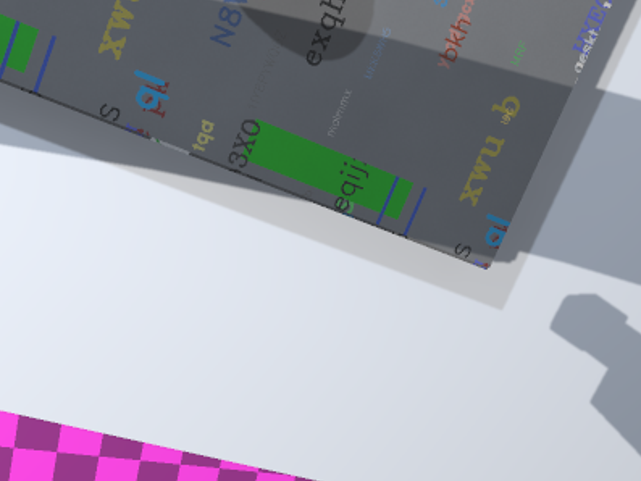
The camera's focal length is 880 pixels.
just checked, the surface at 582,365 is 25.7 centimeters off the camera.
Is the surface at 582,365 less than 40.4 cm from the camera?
Yes
